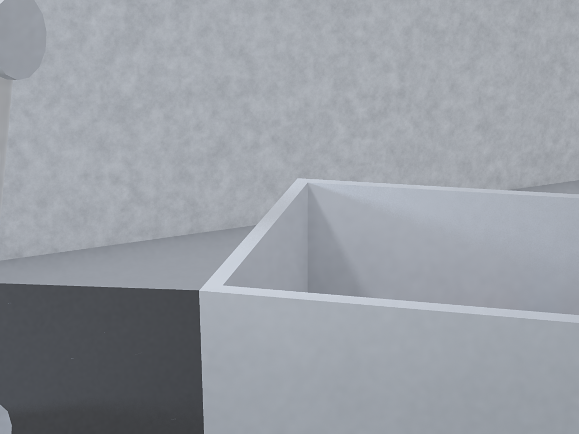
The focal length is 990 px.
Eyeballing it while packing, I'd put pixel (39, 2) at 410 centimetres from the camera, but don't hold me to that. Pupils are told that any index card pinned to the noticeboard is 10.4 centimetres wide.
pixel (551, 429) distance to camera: 64.4 centimetres
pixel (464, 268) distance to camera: 92.7 centimetres
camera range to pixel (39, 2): 390.2 centimetres
